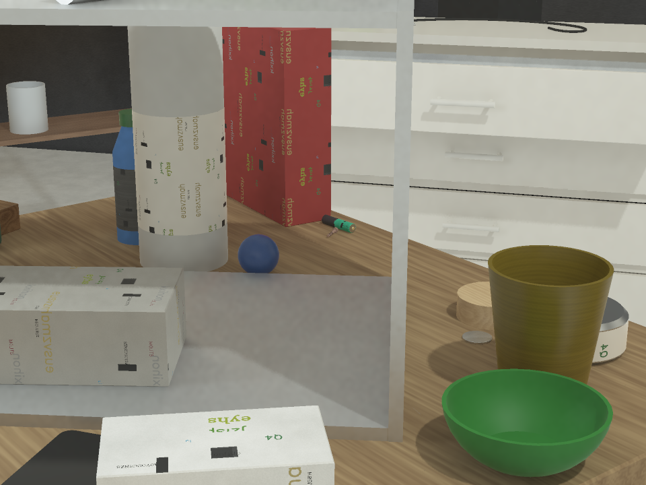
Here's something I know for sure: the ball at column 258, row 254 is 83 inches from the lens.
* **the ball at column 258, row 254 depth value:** 83 inches
